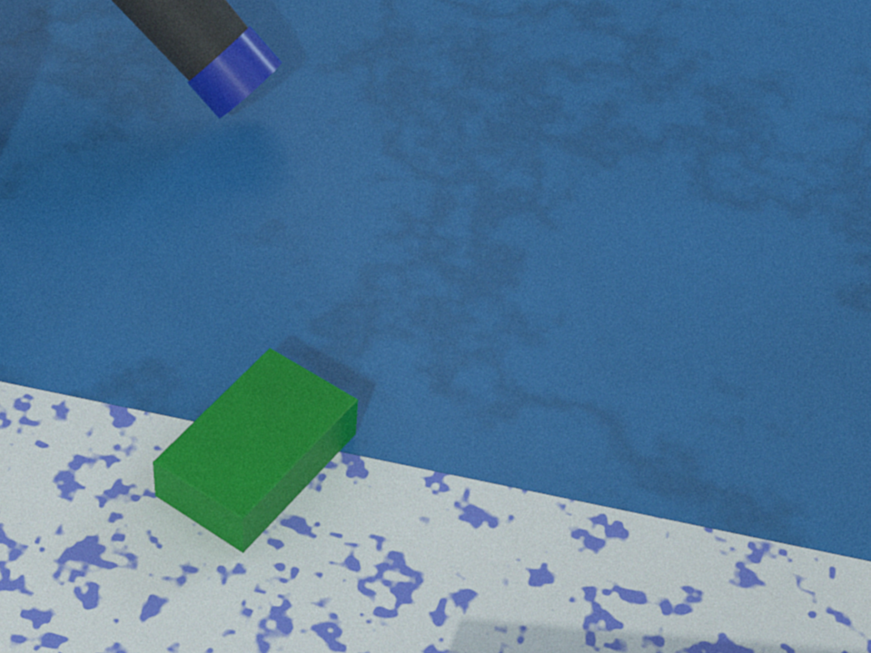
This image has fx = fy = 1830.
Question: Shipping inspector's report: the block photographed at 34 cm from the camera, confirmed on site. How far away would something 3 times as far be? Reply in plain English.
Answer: That comes to 102 cm.

